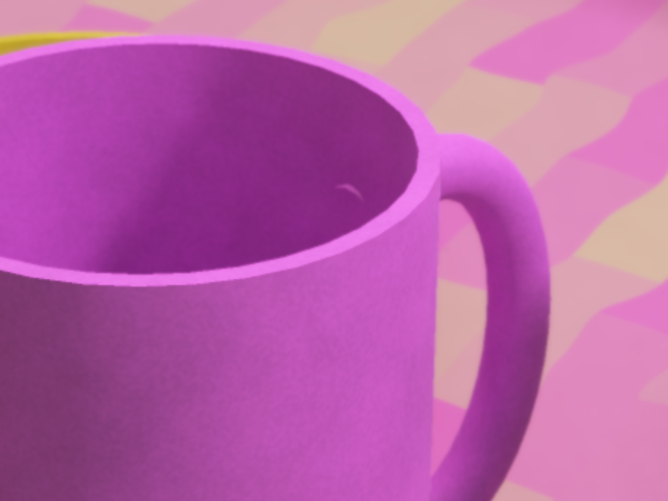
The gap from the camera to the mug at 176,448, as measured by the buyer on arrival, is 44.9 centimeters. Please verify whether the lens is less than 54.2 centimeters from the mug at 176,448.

yes

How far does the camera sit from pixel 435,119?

The depth is 80.6 centimeters.

